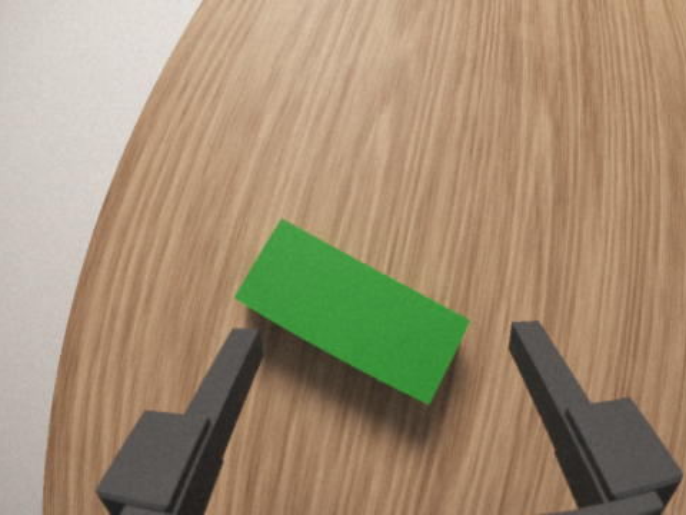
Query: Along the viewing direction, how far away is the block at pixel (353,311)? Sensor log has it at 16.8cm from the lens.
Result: According to the information above, 16.8cm.
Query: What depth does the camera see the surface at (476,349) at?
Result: 18.4cm from the camera.
